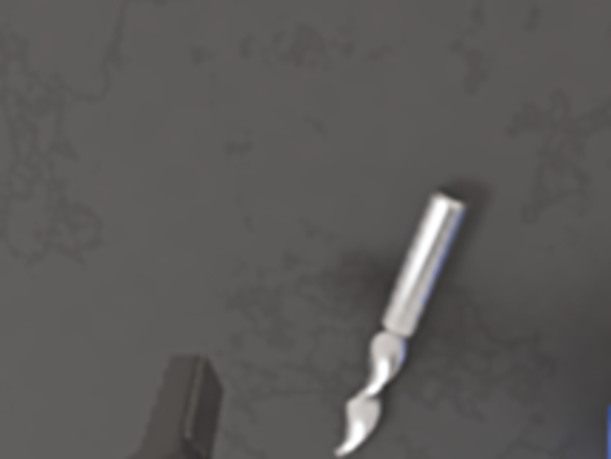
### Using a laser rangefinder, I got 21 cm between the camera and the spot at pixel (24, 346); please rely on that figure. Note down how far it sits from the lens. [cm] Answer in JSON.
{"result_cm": 21}

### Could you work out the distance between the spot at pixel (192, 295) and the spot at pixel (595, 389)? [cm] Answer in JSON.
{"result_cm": 10.5}

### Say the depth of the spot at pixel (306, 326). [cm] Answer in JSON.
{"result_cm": 17.9}

